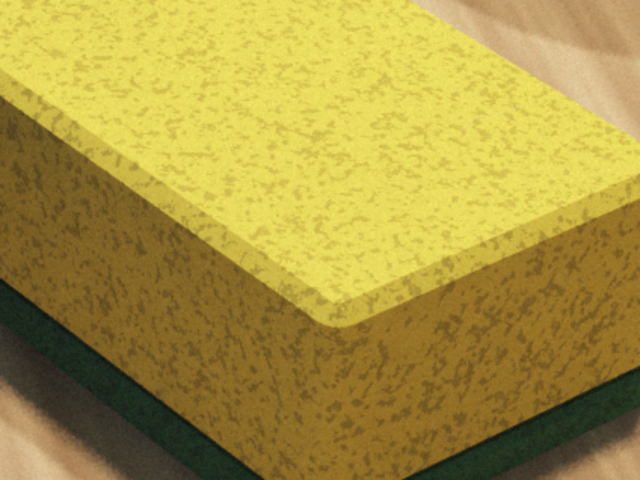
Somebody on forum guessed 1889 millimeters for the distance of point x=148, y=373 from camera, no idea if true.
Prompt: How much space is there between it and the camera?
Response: Point x=148, y=373 sits 447 millimeters from the camera.

